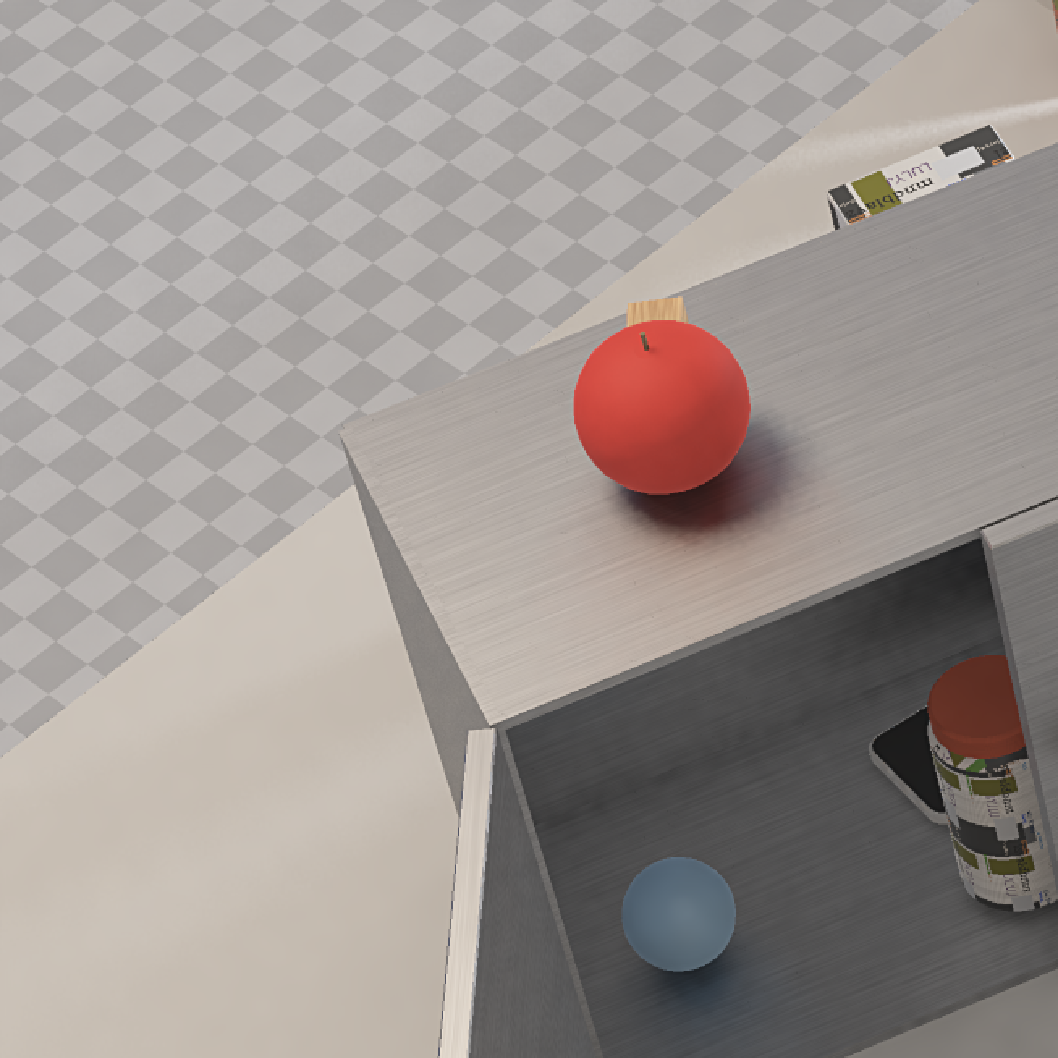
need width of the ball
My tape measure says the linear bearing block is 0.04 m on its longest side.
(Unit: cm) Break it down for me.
Depth ≈ 327.5 cm
Edge pixels: (622, 914), (735, 914)
Apparent size = 735 − 622 = 113 px
Focal length ≈ 6630 px
True size = depth × apparent size / focal length = 327.5 × 113 / 6630 = 5.6 cm
